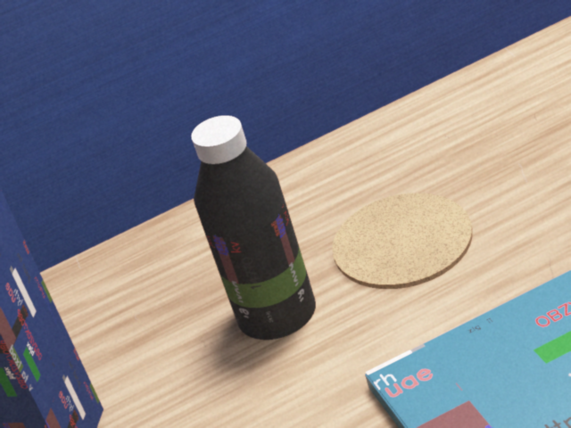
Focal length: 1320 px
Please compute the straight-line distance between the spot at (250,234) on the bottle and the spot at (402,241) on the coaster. 13.5 cm
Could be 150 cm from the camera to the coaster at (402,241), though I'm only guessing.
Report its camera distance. 88 cm
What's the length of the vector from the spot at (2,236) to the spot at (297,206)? 27.9 cm
